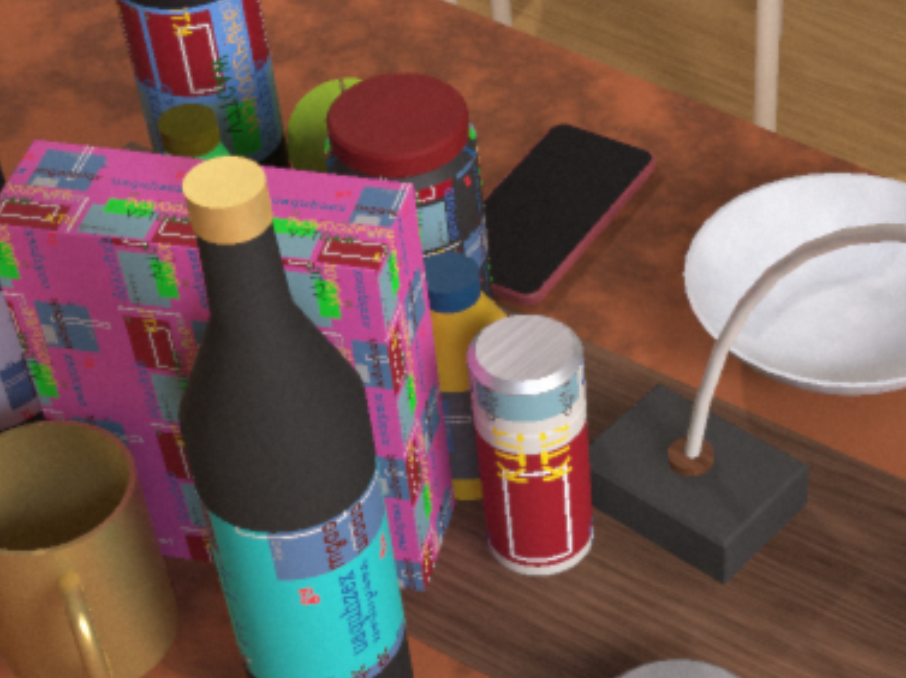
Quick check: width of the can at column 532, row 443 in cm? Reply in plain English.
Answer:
I'd put it at 5.1 cm.
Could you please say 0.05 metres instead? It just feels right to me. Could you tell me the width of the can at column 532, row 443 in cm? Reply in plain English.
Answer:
Roughly 5.1 cm.
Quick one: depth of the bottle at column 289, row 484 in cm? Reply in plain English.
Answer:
It's 81.6 cm away.
